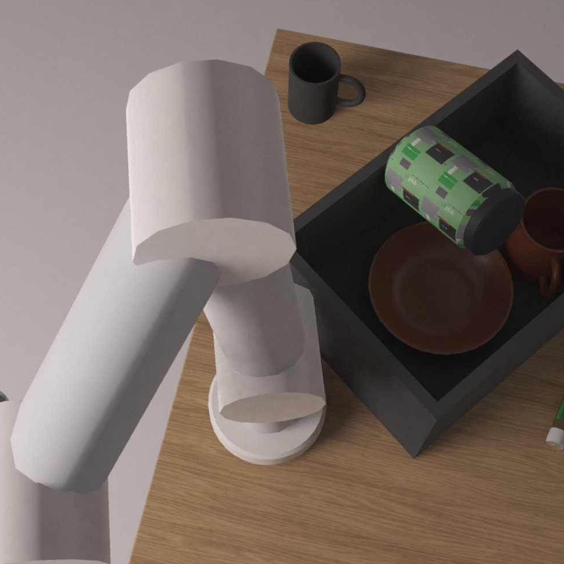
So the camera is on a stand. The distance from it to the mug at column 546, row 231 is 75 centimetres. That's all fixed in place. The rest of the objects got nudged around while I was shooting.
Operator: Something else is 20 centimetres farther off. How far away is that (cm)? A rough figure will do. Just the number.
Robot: 95
